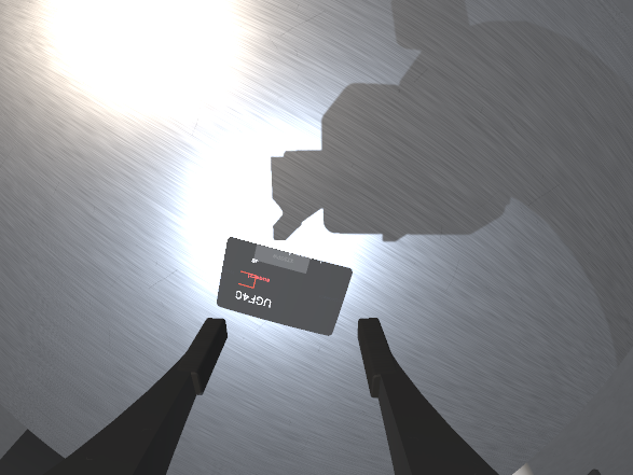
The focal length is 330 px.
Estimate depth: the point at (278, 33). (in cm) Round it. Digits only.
18
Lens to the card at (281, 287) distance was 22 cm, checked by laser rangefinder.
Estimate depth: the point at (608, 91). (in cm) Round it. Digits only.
17
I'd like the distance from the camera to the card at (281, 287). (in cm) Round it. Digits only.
22
